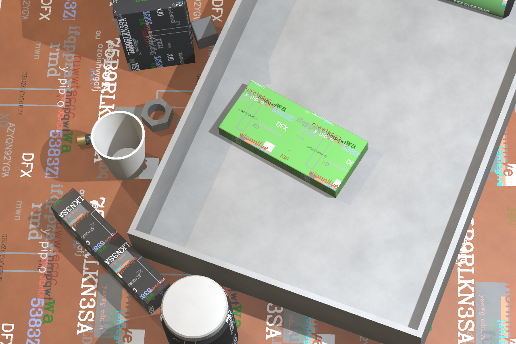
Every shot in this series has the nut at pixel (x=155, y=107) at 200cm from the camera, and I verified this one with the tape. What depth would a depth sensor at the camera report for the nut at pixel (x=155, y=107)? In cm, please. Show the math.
Distance = 200.0 cm (as stated)
No estimate is needed, so the answer is 200.0 cm.
